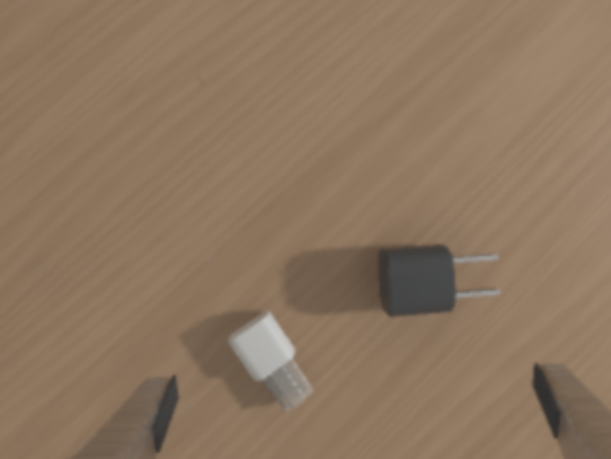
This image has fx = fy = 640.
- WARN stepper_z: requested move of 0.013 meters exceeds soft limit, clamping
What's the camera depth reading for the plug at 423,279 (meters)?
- Around 0.219 meters.
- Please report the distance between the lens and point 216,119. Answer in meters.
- Around 0.235 meters.
